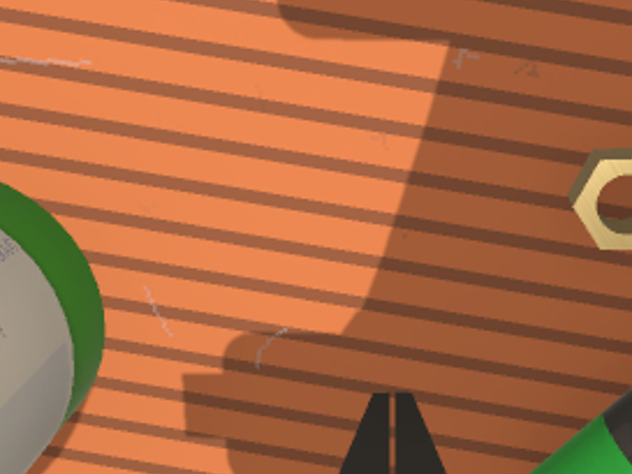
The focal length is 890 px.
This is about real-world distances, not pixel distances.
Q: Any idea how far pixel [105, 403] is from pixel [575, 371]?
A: 9.2 centimetres
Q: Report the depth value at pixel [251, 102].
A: Depth: 16 centimetres.
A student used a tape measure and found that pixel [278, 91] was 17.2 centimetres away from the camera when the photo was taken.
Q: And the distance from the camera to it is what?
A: That's 17.2 centimetres.
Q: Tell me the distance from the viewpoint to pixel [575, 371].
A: 18.2 centimetres.
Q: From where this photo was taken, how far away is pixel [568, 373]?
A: The depth is 18.2 centimetres.
